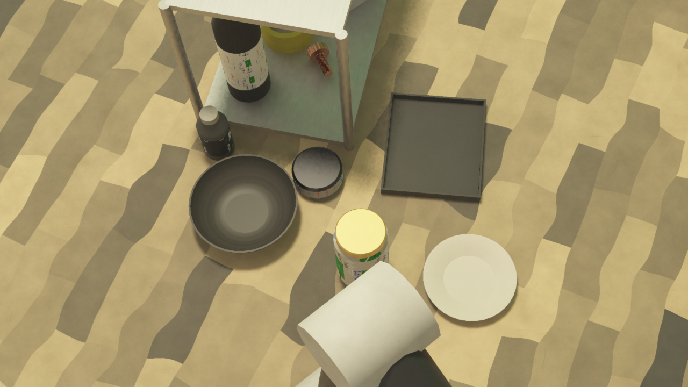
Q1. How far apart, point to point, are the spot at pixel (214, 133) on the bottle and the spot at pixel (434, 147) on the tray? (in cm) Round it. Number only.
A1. 37

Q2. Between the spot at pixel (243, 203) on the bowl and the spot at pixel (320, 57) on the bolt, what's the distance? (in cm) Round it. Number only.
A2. 30

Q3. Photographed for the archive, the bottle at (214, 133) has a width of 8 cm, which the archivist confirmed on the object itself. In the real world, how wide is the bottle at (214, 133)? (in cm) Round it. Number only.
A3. 8

